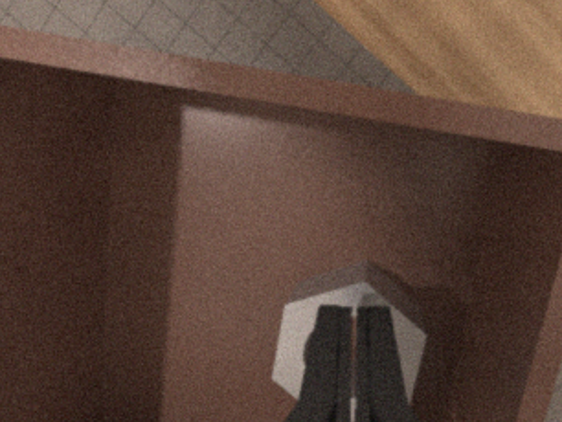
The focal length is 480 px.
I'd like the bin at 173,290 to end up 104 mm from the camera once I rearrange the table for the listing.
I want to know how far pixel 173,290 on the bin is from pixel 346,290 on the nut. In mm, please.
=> Roughly 60 mm in a straight line.
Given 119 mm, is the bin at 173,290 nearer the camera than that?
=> No.
